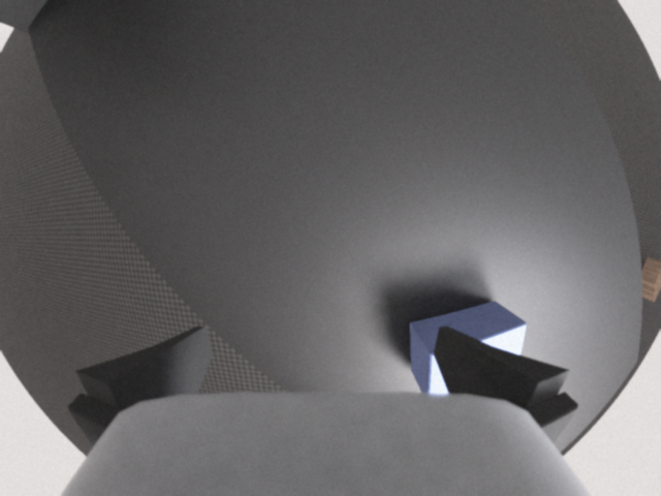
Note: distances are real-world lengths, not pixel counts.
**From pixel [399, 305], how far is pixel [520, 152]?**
20.4 centimetres

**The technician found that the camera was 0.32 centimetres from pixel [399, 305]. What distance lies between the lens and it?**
Roughly 23.5 centimetres. The 0.32 centimetres figure must have the wrong number or unit.

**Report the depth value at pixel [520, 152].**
Estimated at 20.7 centimetres.

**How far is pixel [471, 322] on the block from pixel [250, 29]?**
I get 34.8 centimetres.

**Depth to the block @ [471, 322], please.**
The block @ [471, 322] sits about 21 centimetres away.

